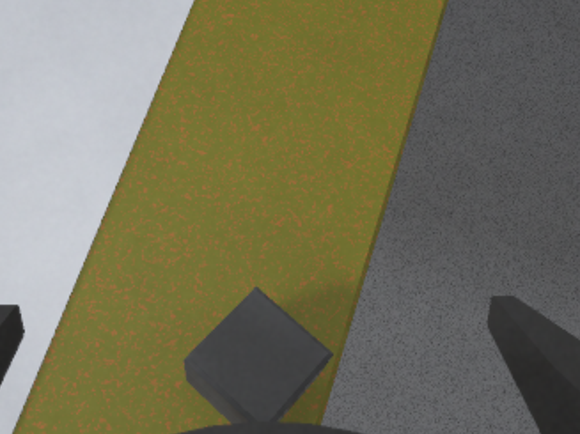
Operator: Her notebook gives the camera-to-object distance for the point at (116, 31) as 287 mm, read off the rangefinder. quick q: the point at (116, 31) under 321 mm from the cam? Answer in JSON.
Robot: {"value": true}
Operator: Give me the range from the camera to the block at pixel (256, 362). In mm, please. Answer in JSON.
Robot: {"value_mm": 190}
